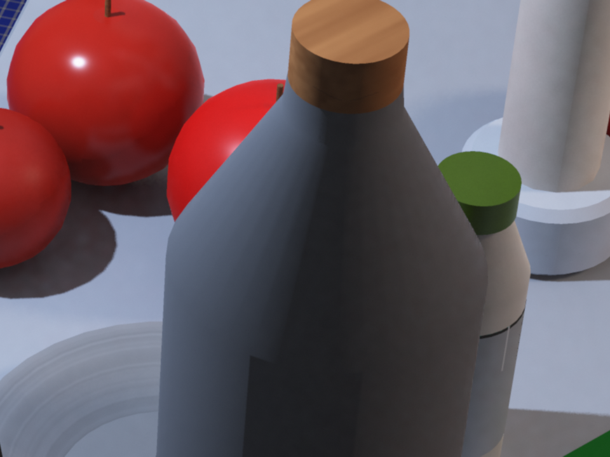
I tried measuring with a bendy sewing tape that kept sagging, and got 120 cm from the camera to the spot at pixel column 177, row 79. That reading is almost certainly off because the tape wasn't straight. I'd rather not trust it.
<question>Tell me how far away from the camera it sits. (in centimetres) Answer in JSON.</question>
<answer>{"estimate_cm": 107}</answer>
